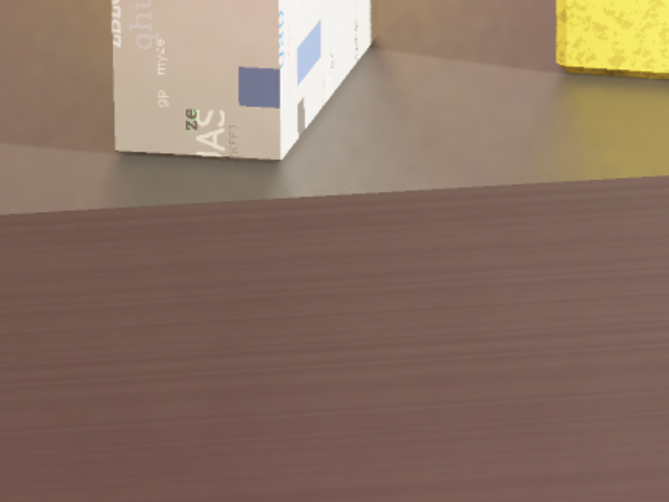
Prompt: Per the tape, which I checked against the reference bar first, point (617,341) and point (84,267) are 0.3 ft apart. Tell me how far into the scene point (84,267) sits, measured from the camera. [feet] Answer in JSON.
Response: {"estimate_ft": 3.5}

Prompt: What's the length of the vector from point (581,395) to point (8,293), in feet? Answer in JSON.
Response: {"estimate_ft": 0.3}

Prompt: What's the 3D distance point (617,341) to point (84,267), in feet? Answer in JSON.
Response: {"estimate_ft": 0.3}

